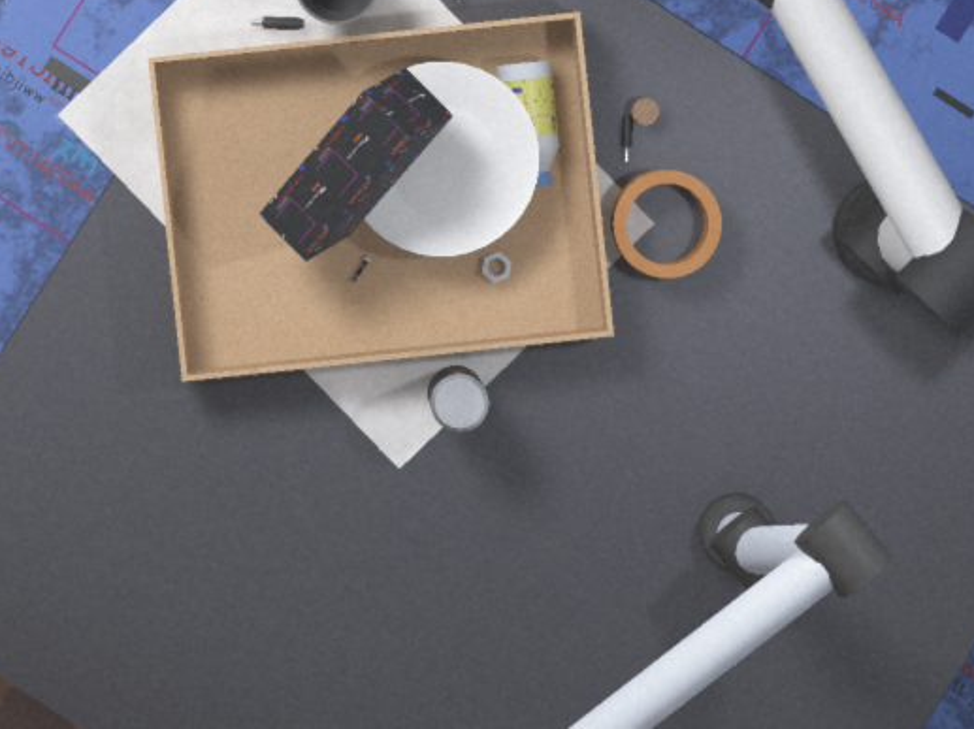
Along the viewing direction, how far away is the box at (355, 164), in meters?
3.83
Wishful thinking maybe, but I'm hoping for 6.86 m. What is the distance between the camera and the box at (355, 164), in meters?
3.83
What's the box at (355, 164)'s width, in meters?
0.08
